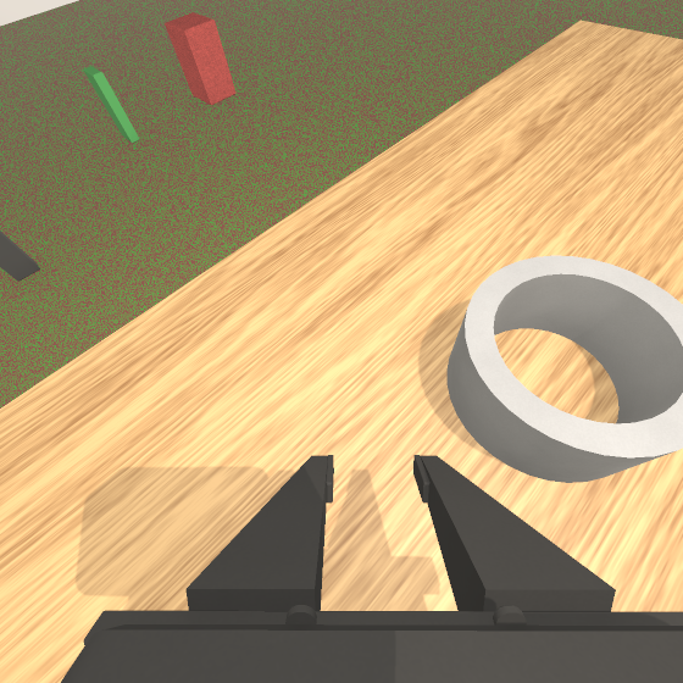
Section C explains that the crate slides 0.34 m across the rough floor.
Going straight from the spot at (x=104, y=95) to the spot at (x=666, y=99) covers 1.89 m.
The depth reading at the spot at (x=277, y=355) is 0.22 m.
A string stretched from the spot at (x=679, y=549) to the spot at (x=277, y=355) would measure 0.21 m.
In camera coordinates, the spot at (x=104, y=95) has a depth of 1.46 m.
